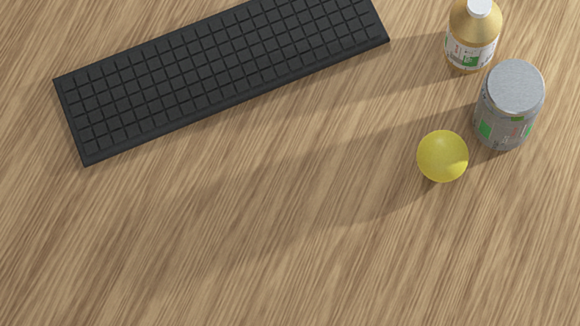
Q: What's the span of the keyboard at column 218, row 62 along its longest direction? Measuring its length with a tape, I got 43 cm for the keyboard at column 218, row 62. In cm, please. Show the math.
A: True size ≈ 43.0 cm (as stated)
Answer: 43.0 cm
